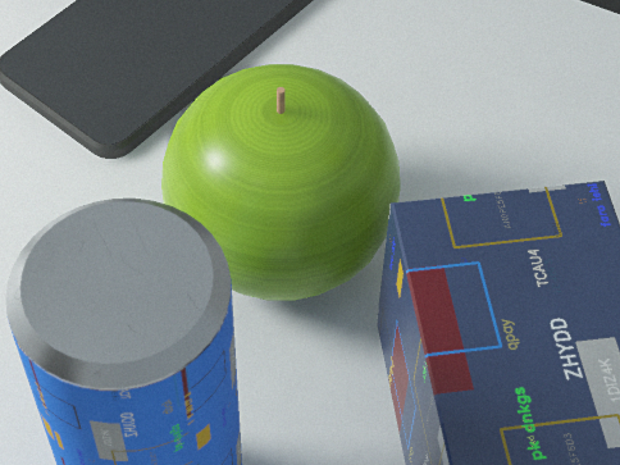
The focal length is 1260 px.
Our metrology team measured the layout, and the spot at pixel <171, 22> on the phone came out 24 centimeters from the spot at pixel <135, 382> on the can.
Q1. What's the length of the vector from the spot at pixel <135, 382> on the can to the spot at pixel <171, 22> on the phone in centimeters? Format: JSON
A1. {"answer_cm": 24}

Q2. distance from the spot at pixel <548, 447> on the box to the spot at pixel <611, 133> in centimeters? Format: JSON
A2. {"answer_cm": 17.5}

